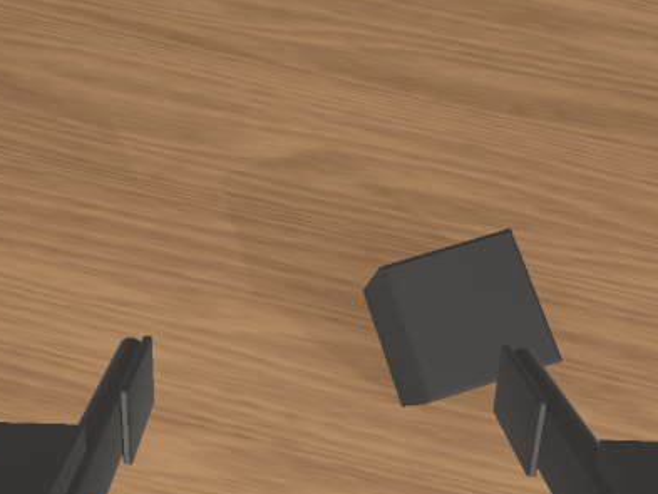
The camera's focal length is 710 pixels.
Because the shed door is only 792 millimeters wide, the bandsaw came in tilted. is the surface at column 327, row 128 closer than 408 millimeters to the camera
Yes.
